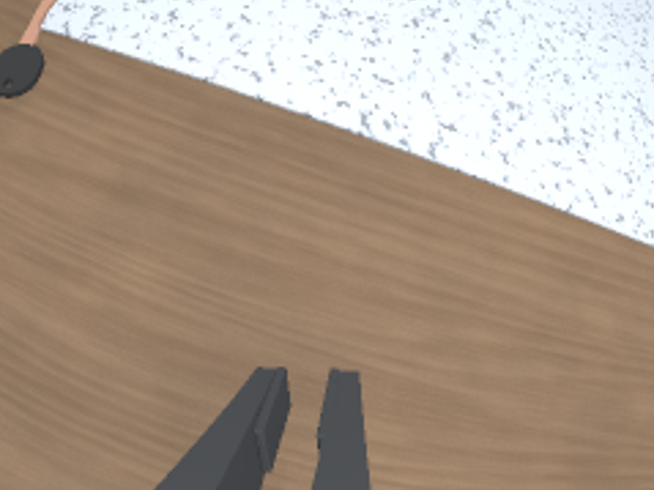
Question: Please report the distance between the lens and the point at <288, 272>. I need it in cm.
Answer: 13.7 centimetres

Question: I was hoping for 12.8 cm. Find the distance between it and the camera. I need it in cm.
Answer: 13.7 centimetres

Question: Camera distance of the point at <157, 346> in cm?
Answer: 12.5 centimetres

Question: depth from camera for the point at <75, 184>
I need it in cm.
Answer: 13.5 centimetres

